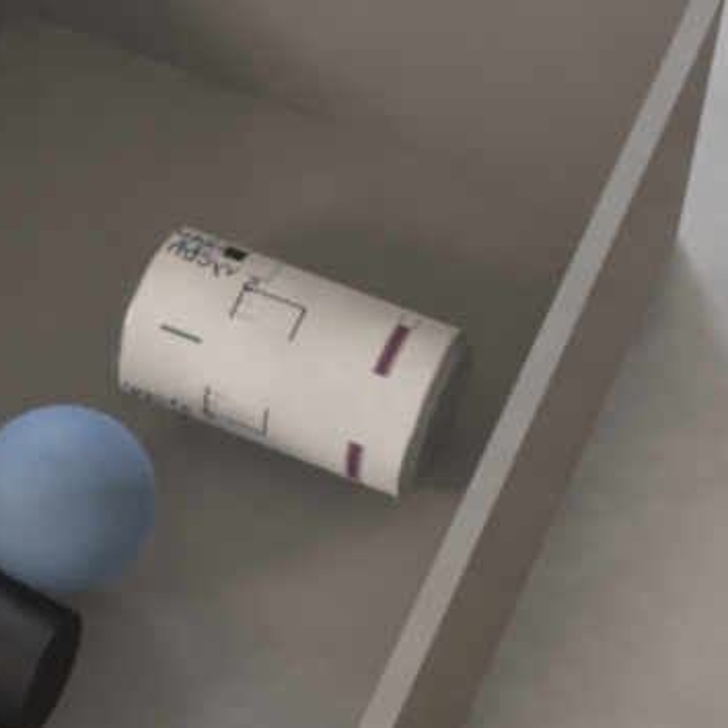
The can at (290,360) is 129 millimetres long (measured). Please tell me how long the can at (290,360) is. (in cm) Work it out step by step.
Physical size: about 12.9 cm (as stated)
There's nothing to calculate: the length is 12.9 cm.
